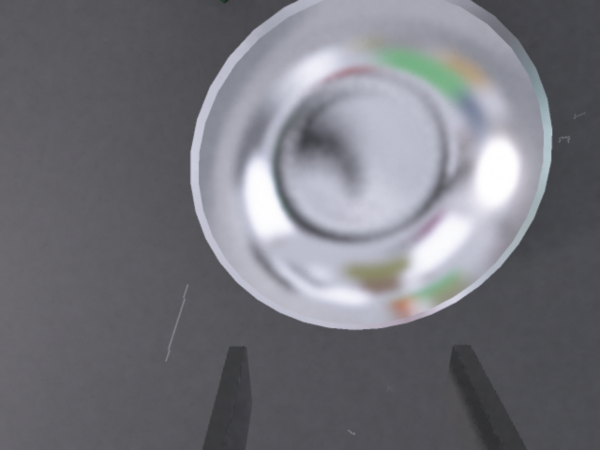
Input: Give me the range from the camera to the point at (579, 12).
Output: Approx. 15.9cm.
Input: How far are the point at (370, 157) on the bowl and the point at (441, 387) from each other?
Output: Approx. 15.4cm.
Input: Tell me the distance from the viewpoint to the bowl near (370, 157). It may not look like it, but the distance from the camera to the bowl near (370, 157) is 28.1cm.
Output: 28.1cm.
